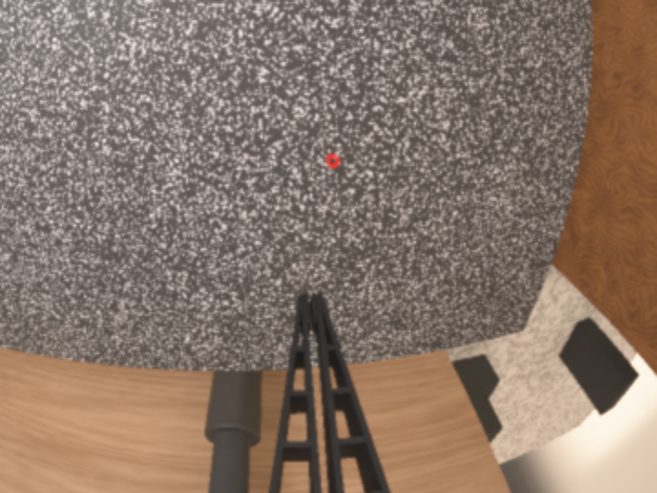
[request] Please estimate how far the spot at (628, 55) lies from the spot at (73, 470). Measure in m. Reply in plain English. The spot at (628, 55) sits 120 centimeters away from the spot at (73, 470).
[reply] The distance from the spot at (628, 55) to the spot at (73, 470) is 1.2 m.
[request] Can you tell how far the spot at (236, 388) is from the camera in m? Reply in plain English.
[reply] The distance from the camera to the spot at (236, 388) is 0.486 m.
